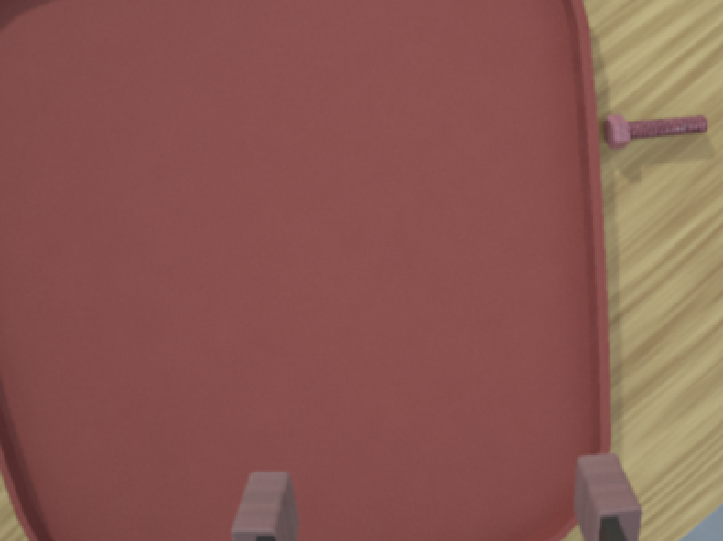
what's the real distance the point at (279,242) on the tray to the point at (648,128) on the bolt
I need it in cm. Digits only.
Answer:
12
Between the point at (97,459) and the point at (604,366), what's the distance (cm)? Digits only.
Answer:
17
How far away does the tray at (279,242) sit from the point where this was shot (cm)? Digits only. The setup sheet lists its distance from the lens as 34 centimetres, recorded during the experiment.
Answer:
34
